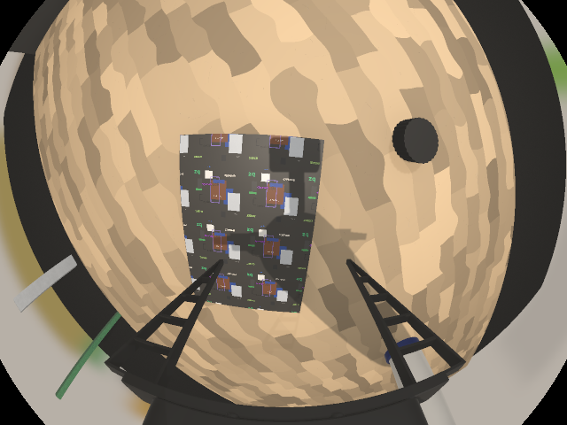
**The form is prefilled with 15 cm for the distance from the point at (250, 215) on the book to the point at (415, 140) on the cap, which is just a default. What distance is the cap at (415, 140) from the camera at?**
17.1 cm.

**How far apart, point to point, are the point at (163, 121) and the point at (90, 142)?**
16.9 cm.

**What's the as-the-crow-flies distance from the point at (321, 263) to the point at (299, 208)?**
8.7 cm.

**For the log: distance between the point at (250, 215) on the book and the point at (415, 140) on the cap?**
20.2 cm.

